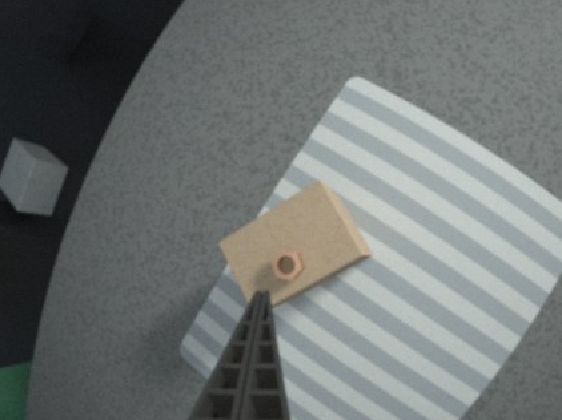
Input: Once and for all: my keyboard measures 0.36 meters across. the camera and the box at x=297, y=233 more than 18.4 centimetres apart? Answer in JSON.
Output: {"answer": true}
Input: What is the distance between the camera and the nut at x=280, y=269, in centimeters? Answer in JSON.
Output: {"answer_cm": 24.2}
